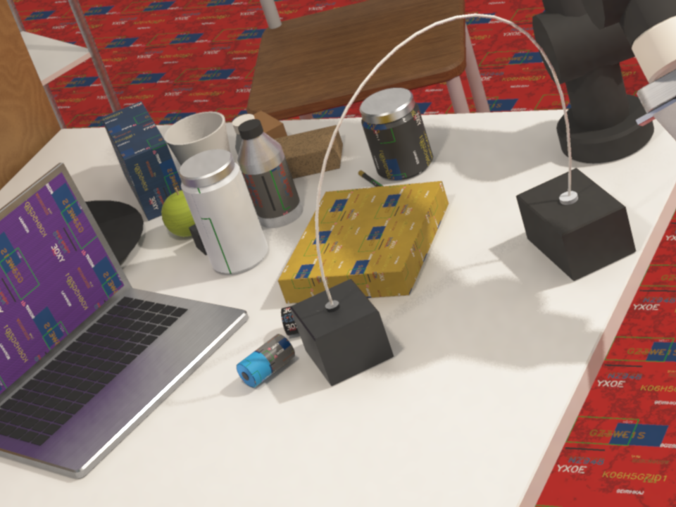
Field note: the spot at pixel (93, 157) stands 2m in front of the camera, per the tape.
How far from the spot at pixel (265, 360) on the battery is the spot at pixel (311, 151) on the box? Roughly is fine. 0.4m.
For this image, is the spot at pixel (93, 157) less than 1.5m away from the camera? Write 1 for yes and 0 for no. 0
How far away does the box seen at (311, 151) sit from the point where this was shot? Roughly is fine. 1.8m.
